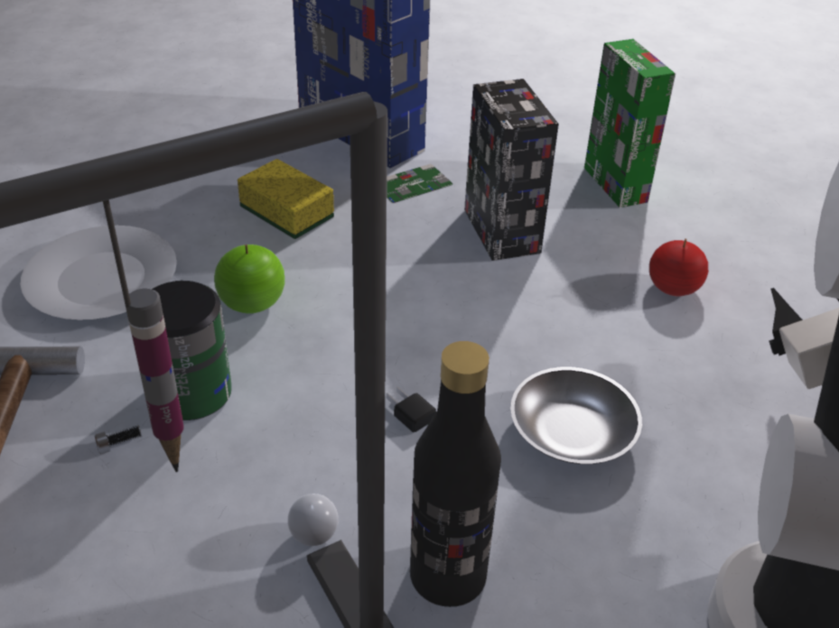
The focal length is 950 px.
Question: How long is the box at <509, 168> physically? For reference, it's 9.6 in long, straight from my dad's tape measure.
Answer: 9.6 in.

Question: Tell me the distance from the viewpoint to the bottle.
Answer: 31.3 in.

